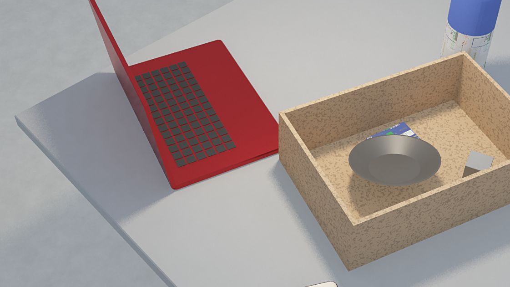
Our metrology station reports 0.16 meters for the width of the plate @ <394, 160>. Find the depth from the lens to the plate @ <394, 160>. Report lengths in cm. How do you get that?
True size = 16.0 cm (your figure)
Opposite edges: (348, 160), (441, 160)
Size in the image = 441 − 348 = 93 px
Focal length ≈ 730 px
Depth = focal length × true size / size in the image = 730 × 16.0 / 93 = 125.6 cm
